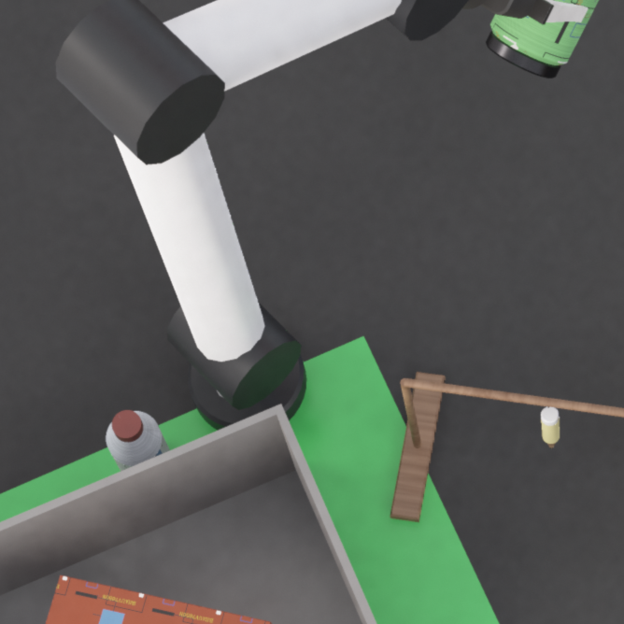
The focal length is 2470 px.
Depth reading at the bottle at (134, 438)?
roughly 248 centimetres

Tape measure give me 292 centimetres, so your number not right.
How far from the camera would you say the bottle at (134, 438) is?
292 centimetres

